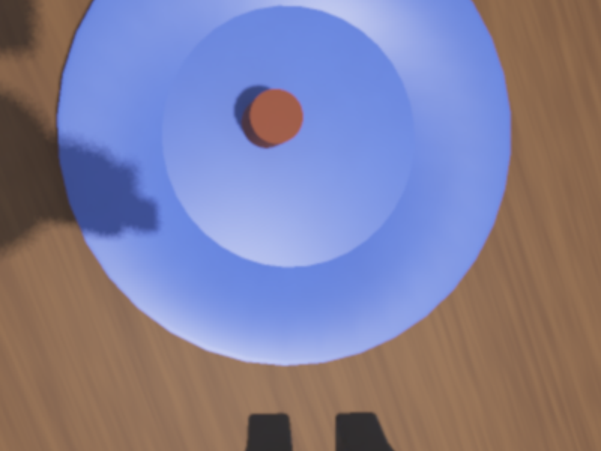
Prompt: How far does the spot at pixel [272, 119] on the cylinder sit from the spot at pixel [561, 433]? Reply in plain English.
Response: Around 28.5 cm, point to point.

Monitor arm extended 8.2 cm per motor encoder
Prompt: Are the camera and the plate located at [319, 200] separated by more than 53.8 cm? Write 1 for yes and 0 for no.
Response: 0

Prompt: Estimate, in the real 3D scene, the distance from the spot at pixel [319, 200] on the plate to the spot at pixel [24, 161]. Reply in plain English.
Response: The distance is about 17.1 cm.

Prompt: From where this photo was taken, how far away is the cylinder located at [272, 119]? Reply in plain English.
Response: It's 34.1 cm away.

